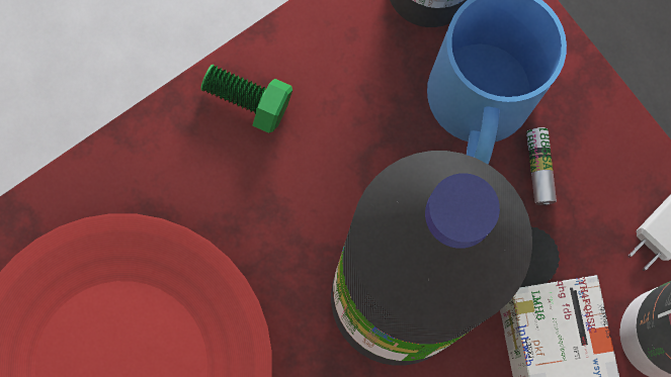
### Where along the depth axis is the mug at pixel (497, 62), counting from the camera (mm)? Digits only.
896

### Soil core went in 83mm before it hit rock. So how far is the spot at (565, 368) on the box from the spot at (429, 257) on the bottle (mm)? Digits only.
252

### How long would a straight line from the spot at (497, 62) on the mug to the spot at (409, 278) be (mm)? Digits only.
327

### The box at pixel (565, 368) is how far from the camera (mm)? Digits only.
807

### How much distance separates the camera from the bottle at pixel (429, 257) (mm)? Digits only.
588

